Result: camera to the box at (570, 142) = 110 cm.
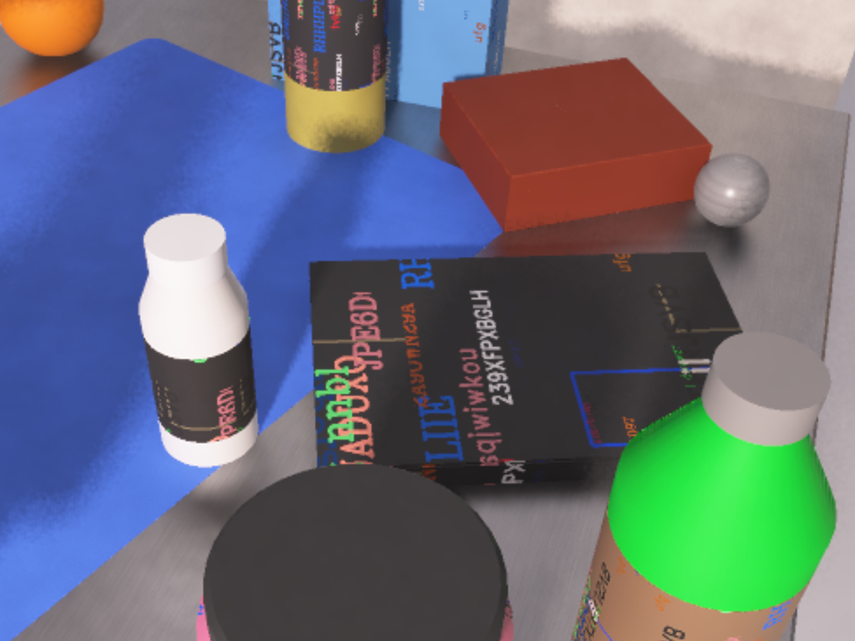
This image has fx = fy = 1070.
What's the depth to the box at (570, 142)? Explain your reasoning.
Depth ≈ 110.0 cm (as stated)
So the depth is 110.0 cm.
